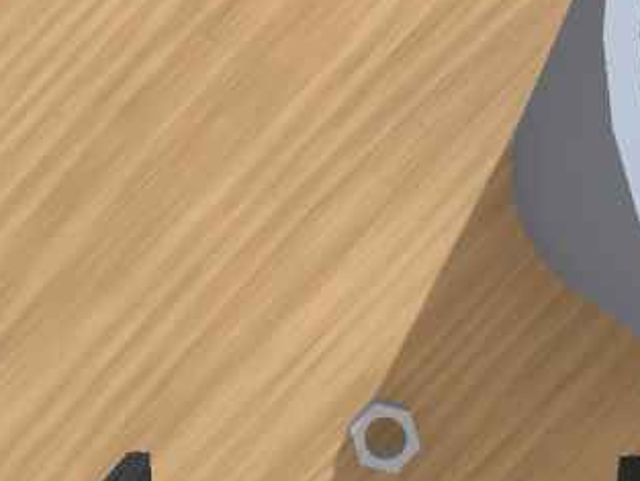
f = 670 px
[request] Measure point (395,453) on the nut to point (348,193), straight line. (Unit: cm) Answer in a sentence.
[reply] The segment joining point (395,453) on the nut and point (348,193) has a length of 5.6 cm.
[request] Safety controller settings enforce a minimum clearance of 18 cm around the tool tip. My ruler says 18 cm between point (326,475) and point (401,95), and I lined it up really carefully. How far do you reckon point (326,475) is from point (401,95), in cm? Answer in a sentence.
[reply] A straight line from point (326,475) to point (401,95) would be 18 cm long.
